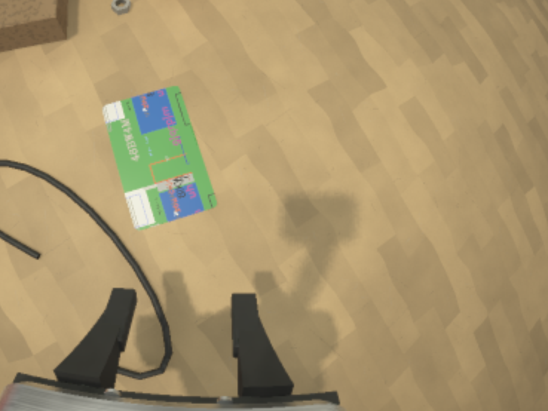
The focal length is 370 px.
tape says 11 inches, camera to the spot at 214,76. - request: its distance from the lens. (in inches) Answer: 11
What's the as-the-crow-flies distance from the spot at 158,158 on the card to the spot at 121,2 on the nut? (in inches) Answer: 6
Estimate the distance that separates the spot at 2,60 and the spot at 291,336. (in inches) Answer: 13
